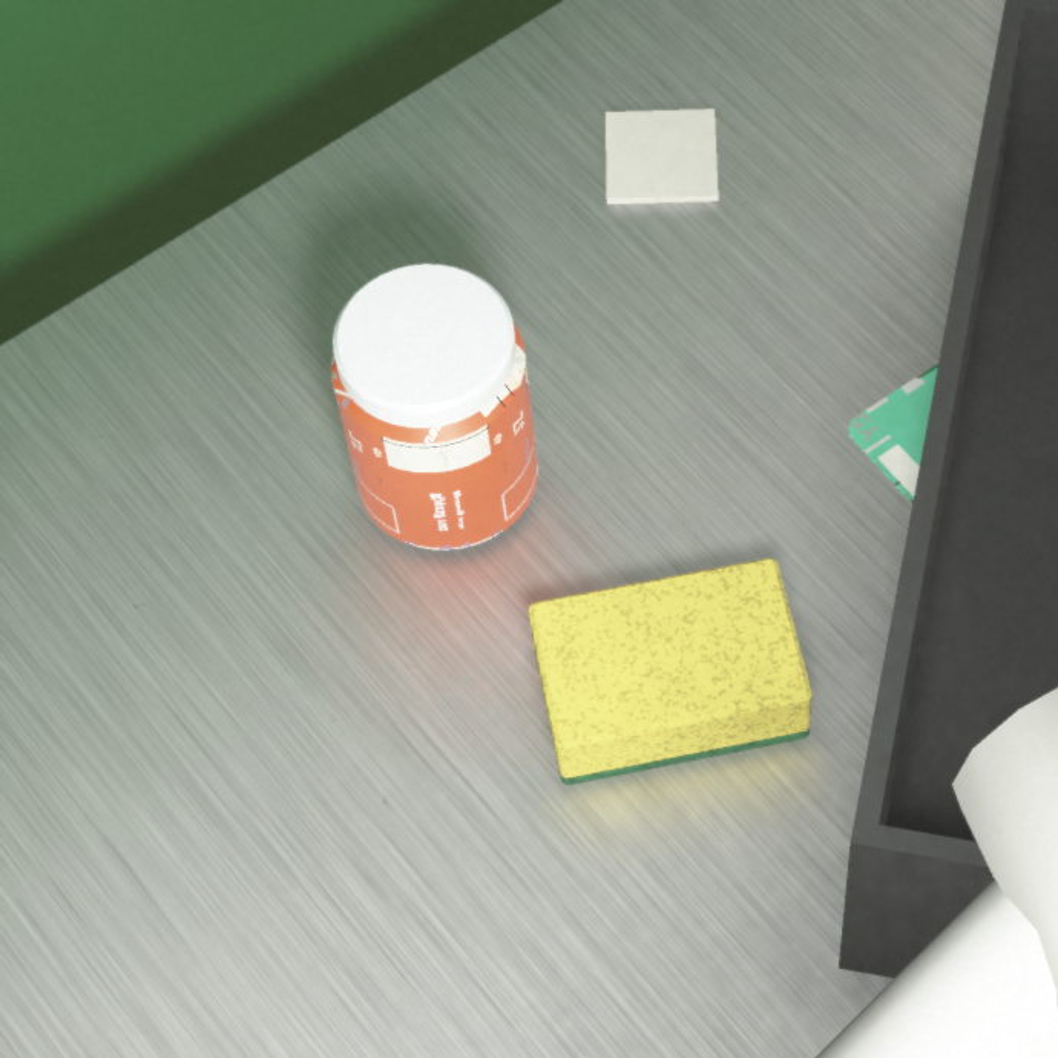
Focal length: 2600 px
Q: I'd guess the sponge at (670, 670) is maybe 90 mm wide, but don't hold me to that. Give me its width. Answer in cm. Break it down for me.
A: Distance from the camera ≈ 104.8 cm
Opposite edges: (654, 580), (690, 759)
Size in pixels = sqrt((690 - 654)^2 + (759 - 580)^2) = 183 px
Actual size = distance from the camera * size in pixels / focal length = 104.8 * 183 / 2600 = 7.4 cm
